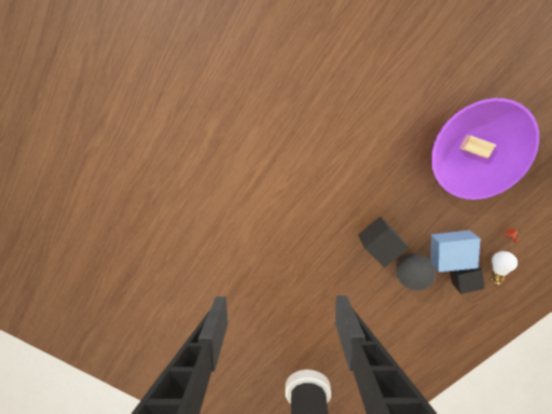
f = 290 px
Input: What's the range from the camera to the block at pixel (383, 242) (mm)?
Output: 424
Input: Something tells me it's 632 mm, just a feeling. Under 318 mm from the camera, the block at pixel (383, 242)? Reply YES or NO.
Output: NO
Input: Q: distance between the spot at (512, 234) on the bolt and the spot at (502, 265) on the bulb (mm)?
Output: 50
